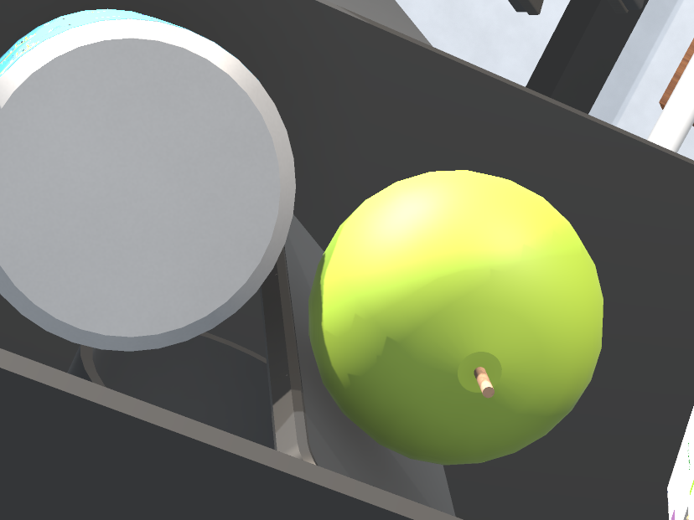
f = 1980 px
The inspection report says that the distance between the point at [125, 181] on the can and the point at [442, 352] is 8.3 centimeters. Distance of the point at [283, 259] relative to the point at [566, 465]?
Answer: approx. 16.7 centimeters
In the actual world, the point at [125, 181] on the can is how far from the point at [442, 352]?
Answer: 8.3 centimeters
